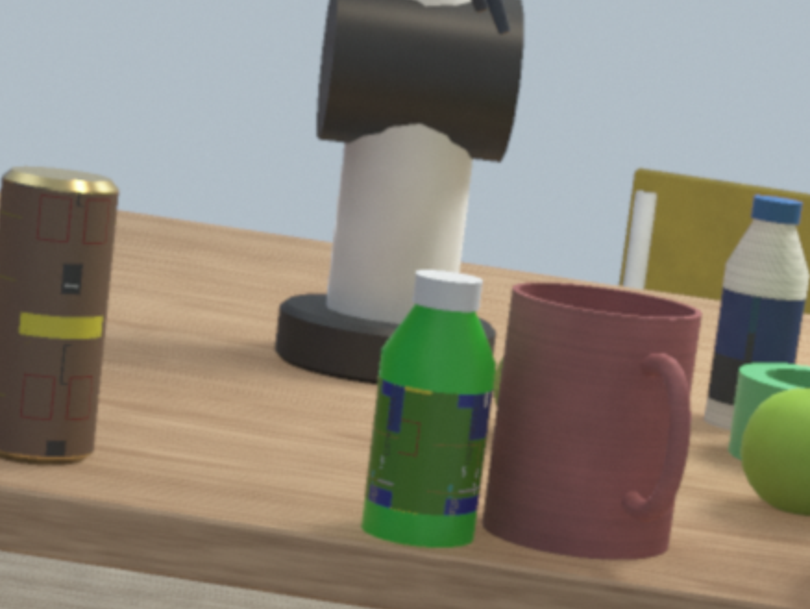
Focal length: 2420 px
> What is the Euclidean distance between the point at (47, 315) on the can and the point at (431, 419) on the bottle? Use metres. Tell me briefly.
It's about 0.192 m.
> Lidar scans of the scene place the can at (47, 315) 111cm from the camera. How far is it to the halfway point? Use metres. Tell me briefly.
That comes to 0.555 m.
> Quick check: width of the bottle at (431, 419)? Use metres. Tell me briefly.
0.051 m wide.
